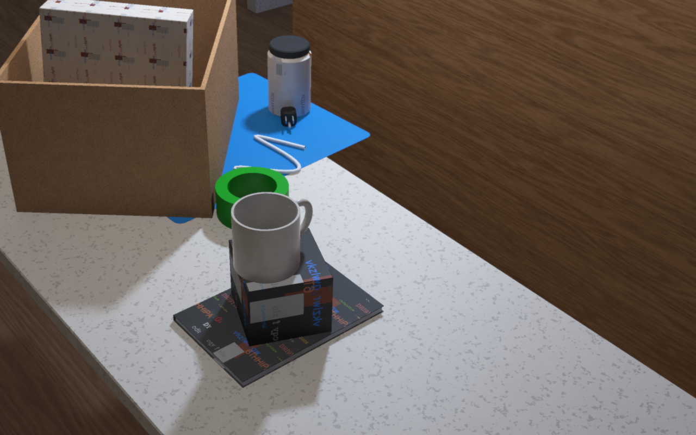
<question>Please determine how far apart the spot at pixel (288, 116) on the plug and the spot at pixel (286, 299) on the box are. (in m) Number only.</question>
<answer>0.581</answer>
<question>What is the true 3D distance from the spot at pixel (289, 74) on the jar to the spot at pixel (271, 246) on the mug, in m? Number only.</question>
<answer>0.604</answer>
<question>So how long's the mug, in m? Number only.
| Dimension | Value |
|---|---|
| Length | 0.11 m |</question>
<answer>0.11</answer>
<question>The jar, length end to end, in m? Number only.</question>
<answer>0.12</answer>
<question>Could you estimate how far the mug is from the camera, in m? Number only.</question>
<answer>1.063</answer>
